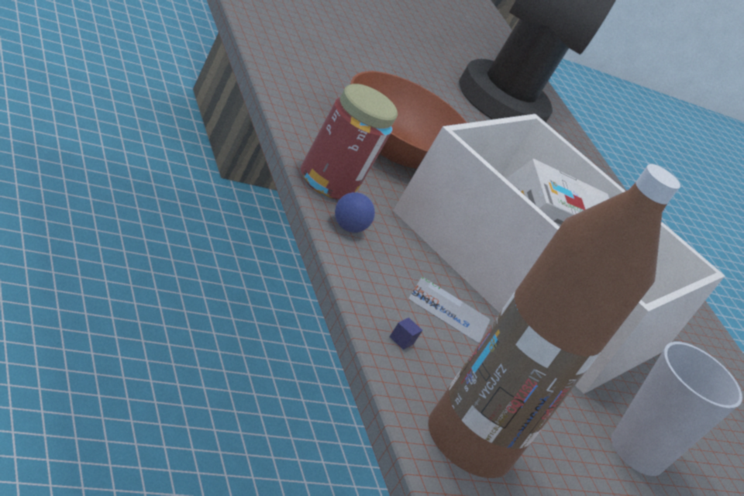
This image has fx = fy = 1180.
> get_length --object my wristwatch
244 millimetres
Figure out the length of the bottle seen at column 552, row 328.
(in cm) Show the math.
Depth ≈ 98.3 cm
Edges: (451, 461), (668, 172)
Size in pixels = sqrt((668 - 451)^2 + (461 - 172)^2) = 361 px
True size = depth * size in pixels / focal length = 98.3 * 361 / 1180 = 30.1 cm
